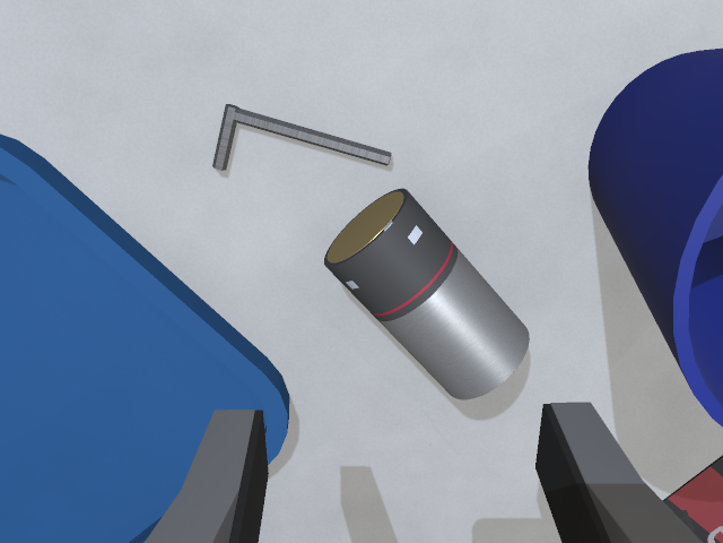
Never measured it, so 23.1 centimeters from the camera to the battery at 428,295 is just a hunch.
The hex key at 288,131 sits 20.4 centimeters from the camera.
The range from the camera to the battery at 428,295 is 19.5 centimeters.
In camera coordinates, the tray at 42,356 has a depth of 23.4 centimeters.
